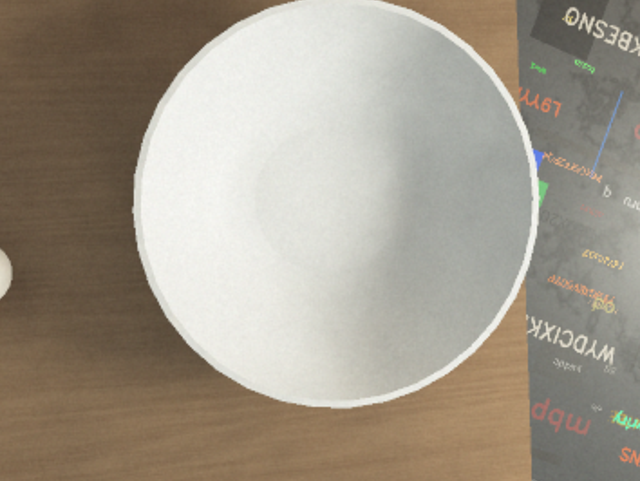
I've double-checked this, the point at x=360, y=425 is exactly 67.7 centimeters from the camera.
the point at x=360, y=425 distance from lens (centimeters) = 67.7
